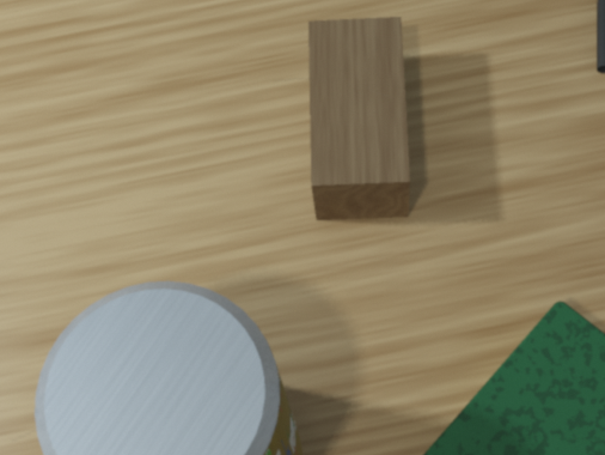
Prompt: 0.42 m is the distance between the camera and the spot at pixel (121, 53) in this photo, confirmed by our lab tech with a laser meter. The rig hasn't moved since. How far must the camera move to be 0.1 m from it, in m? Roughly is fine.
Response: 0.32

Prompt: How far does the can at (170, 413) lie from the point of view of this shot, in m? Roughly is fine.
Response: 0.27

